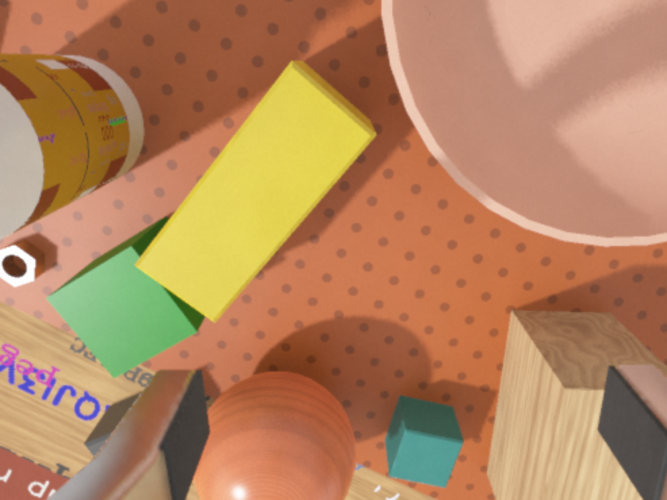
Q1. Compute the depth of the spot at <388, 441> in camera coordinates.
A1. Roughly 248 millimetres.

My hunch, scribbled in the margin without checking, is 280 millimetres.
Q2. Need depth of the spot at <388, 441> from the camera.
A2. 248 millimetres.

